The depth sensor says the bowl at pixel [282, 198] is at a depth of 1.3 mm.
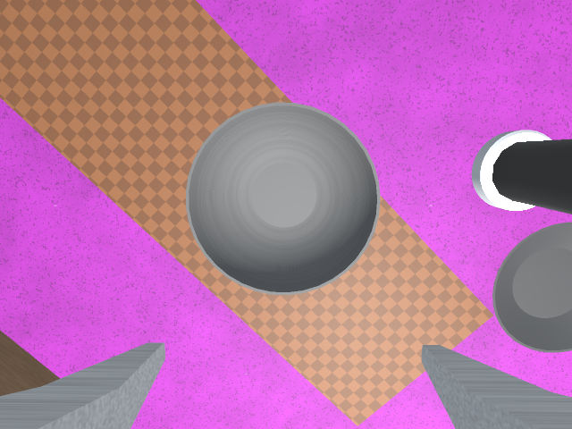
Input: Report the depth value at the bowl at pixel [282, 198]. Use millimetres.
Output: It looks closer to 388 mm, so I'd double-check that 1.3 mm.
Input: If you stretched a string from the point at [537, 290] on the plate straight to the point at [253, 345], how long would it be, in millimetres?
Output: 363 mm
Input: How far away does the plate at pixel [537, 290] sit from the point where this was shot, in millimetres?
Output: 404 mm
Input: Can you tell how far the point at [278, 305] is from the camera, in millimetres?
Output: 416 mm
